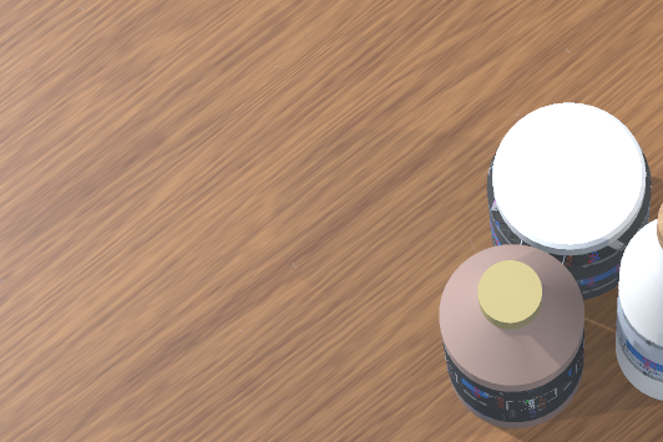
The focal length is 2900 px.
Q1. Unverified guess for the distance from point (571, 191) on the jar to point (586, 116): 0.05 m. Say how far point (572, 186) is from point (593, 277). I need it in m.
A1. roughly 0.06 m

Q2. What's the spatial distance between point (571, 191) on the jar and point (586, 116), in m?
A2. It comes to 0.04 m.

